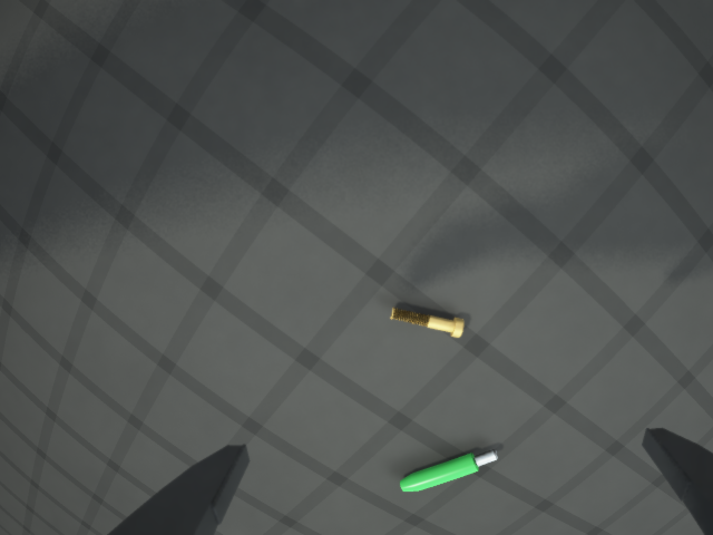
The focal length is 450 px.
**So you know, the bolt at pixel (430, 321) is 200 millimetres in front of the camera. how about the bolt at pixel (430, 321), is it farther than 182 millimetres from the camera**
Yes

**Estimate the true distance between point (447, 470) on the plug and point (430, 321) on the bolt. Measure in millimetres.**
Roughly 91 millimetres

